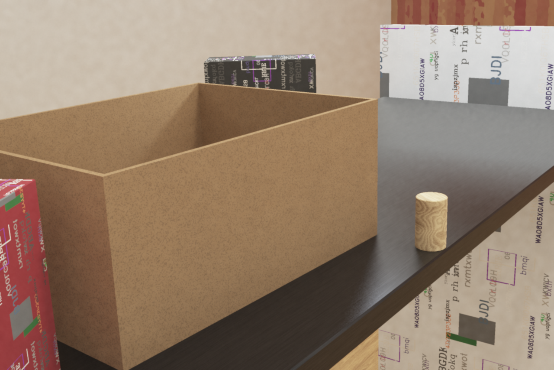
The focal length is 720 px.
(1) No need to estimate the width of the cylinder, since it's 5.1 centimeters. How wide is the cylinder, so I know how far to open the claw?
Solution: 5.1 centimeters
